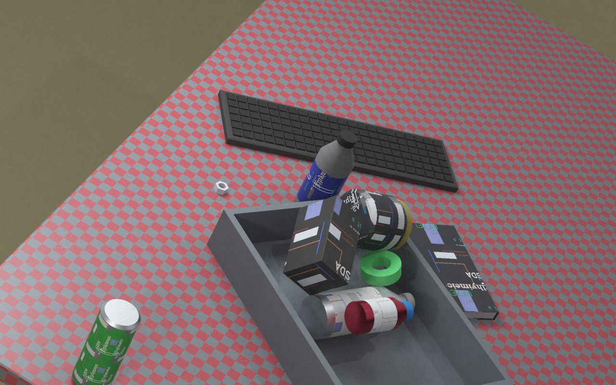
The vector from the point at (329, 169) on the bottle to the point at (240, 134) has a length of 0.7 feet.
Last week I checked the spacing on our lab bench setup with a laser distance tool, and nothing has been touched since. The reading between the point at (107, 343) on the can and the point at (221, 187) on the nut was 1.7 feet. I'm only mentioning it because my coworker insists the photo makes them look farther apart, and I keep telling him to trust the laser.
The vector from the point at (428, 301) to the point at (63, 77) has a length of 6.2 feet.
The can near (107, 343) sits 6 feet from the camera.
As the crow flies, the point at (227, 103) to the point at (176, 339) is 1.9 feet.
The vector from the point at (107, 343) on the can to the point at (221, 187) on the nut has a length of 1.7 feet.
